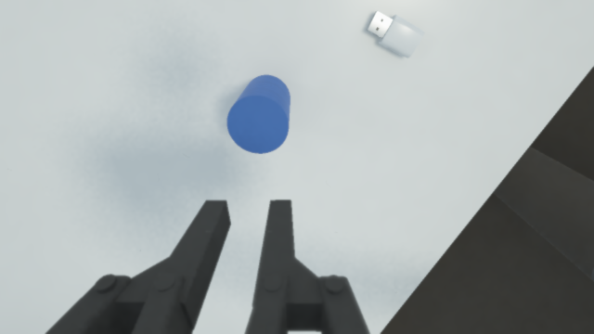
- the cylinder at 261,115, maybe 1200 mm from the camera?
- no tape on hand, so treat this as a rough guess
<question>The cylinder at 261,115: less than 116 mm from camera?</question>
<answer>No</answer>
